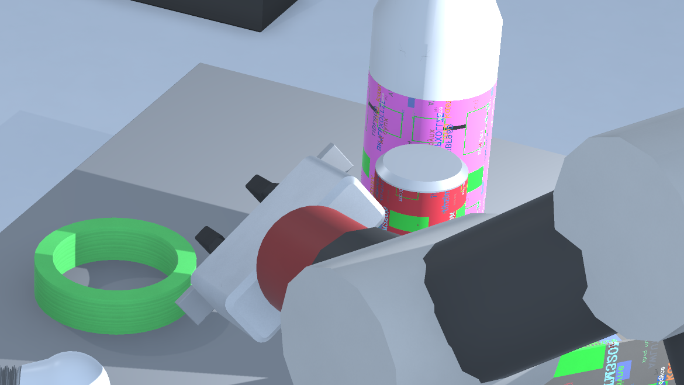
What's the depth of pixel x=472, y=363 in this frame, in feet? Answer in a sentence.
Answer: Relative to the camera, pixel x=472, y=363 sits at a depth of 4 ft.
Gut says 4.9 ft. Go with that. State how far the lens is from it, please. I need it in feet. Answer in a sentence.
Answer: In camera coordinates, pixel x=472, y=363 has a depth of 4 ft.
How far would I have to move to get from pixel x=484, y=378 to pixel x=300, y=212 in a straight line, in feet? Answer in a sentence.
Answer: As the crow flies, pixel x=484, y=378 to pixel x=300, y=212 is 0.6 ft.
